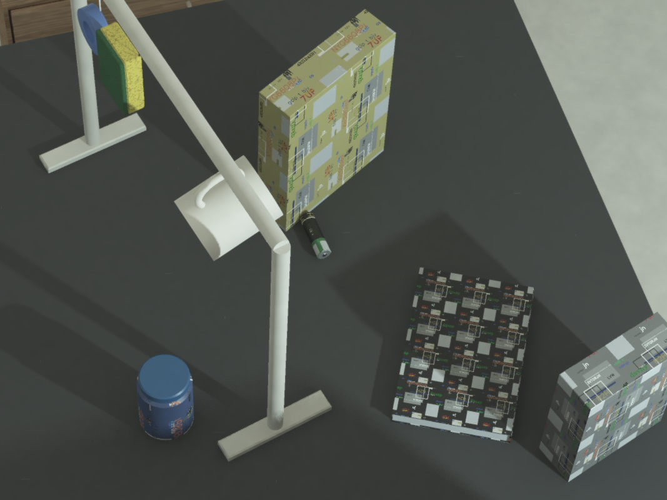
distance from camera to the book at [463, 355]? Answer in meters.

2.77 metres

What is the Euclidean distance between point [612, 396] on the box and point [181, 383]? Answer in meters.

0.55 metres

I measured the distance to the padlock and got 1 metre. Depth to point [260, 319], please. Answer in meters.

2.81 metres

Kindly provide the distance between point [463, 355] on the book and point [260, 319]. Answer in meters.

0.29 metres

